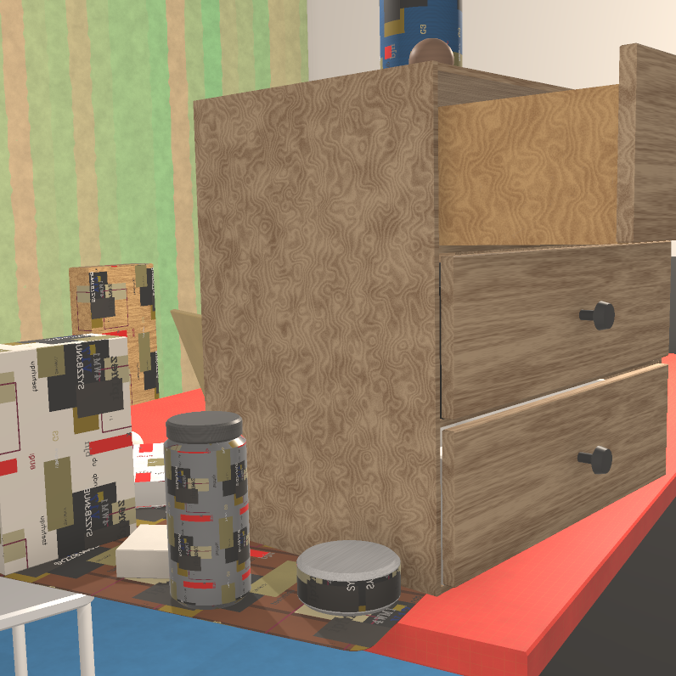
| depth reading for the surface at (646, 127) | 636 millimeters. |
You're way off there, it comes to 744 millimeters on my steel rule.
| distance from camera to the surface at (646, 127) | 744 millimeters. |
